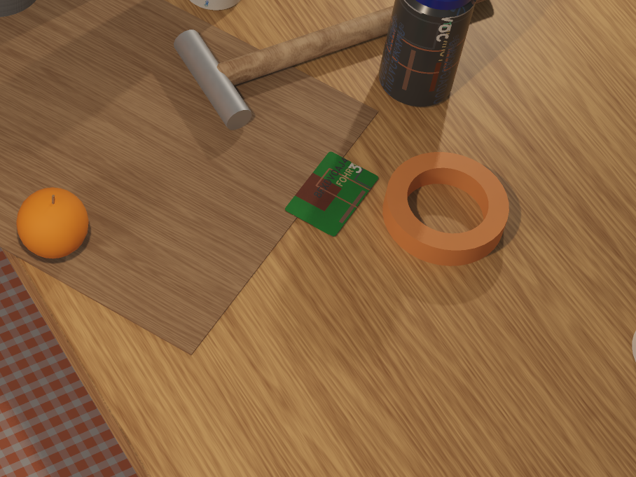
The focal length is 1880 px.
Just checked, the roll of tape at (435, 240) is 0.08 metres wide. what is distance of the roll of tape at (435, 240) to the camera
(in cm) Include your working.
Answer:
Actual span ≈ 8.0 cm, as given
Edge pixels: (385, 194), (505, 223)
Span in pixels = √((505 - 385)² + (223 - 194)²) = 123 px
Distance = focal length · actual span / span in pixels = 1880 · 8.0 / 123 = 122.3 cm
